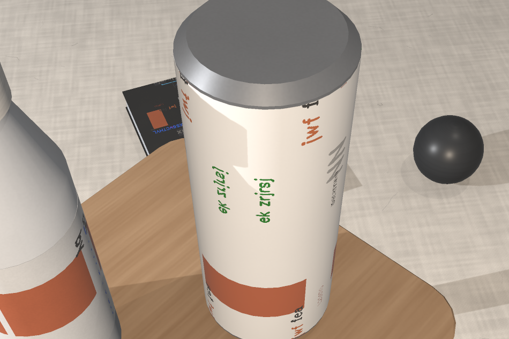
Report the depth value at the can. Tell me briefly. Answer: The camera is 7.6 inches from the can.
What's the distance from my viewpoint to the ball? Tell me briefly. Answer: Somewhere near 22.1 inches.
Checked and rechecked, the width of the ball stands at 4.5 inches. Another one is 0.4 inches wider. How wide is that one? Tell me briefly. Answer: That would be 4.9 inches.
